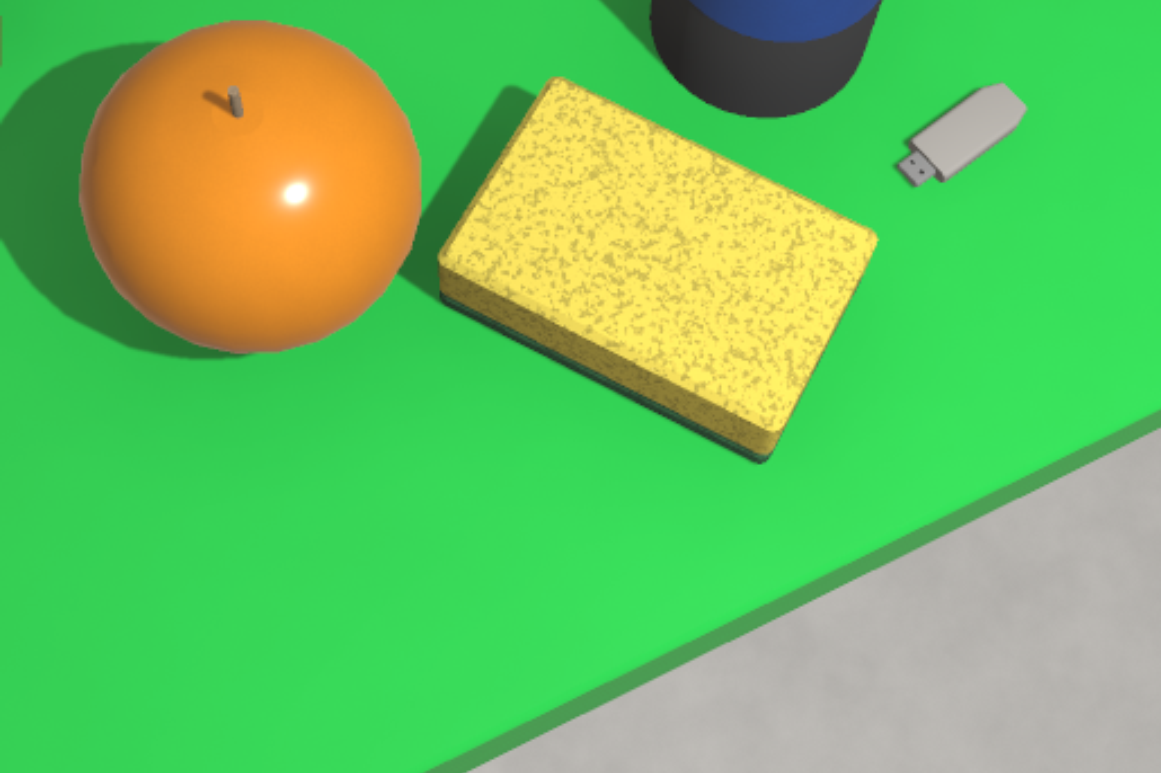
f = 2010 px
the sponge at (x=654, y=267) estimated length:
9.2 cm.
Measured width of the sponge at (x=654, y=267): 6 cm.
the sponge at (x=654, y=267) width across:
6 cm.
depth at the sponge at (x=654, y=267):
45.7 cm.
